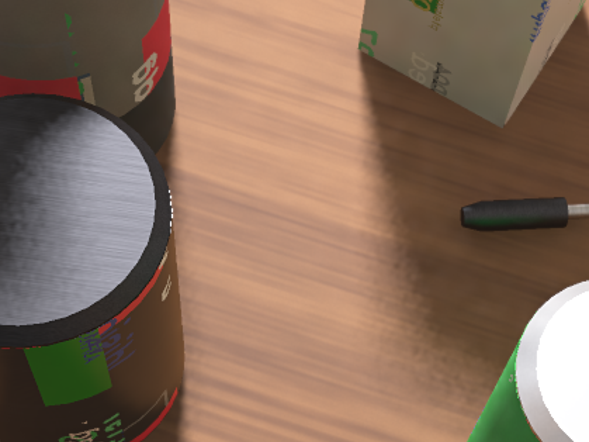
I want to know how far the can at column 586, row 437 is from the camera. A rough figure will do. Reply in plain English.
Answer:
The camera depth at the can at column 586, row 437 is 29cm.
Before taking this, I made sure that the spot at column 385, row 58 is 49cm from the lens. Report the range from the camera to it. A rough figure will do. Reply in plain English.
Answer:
The camera depth at the spot at column 385, row 58 is 49cm.
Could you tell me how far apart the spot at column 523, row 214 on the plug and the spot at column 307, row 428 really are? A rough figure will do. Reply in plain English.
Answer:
Straight-line distance, the spot at column 523, row 214 on the plug to the spot at column 307, row 428: 11cm.
